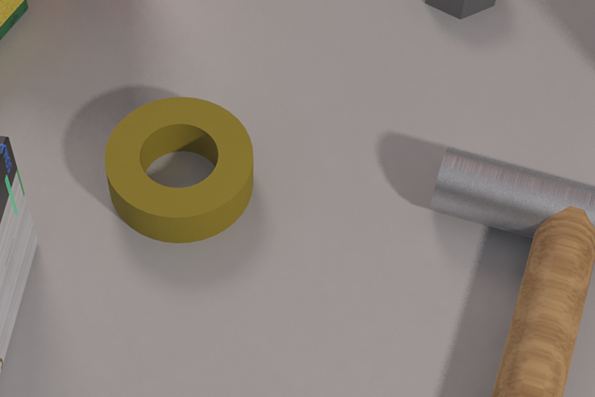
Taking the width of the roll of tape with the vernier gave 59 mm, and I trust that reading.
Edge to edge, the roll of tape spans 59 mm.
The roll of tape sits 484 mm from the camera.
